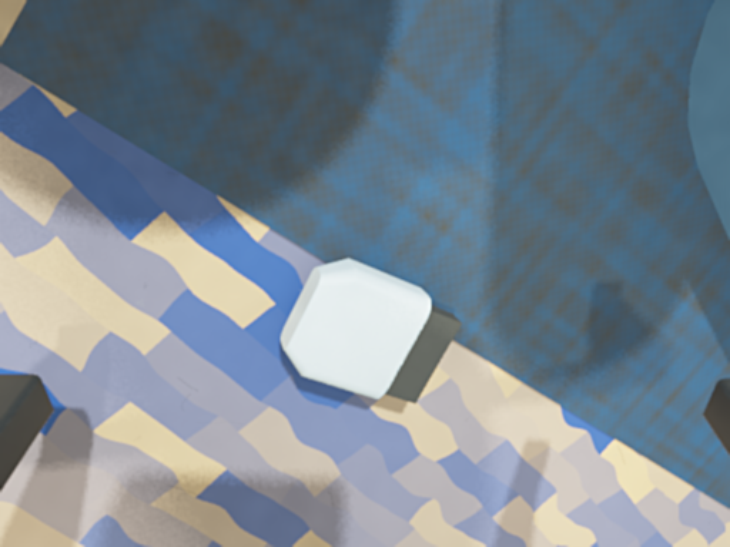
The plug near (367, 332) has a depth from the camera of 11.9 cm.
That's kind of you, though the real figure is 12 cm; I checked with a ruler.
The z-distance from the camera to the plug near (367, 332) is 12 cm.
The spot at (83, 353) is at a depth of 11.8 cm.
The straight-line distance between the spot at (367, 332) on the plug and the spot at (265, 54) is 5.8 cm.
